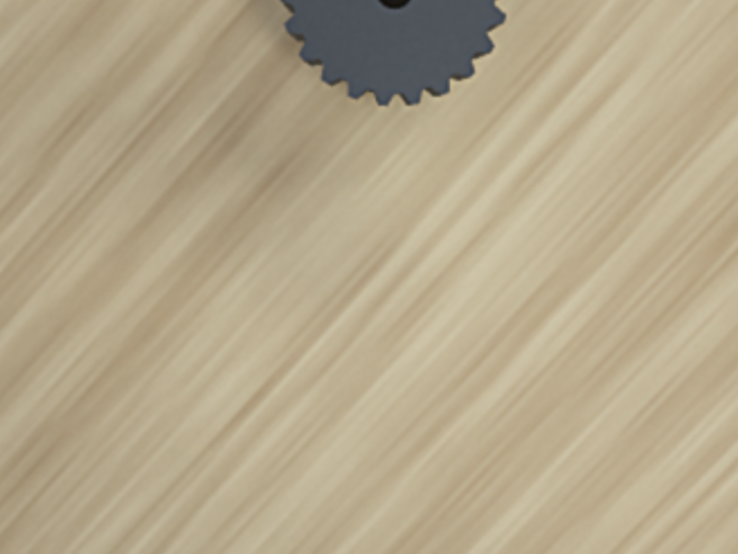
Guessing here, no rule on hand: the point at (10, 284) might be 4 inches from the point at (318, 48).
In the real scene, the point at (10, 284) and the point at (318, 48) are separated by 3 inches, point to point.
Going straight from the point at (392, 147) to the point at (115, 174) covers 2 inches.
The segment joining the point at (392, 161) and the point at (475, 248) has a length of 1 inch.
